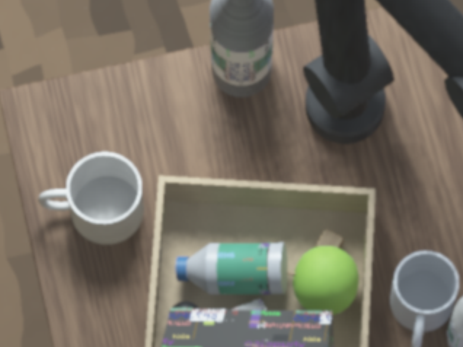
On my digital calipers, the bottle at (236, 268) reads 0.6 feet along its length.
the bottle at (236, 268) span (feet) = 0.6
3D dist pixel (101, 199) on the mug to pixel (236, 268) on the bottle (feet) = 0.9
